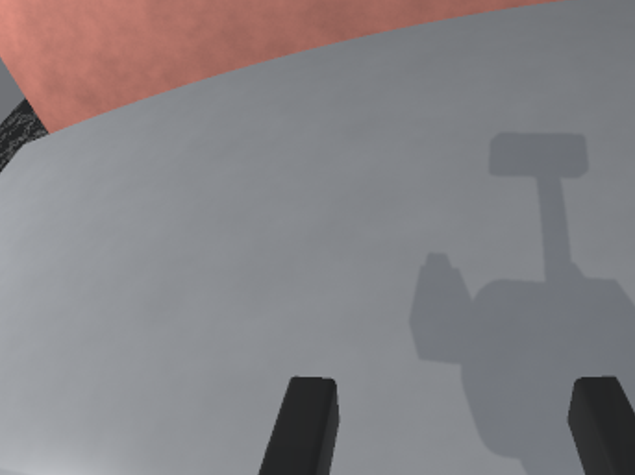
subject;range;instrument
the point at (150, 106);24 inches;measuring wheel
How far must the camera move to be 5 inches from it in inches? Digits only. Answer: 19
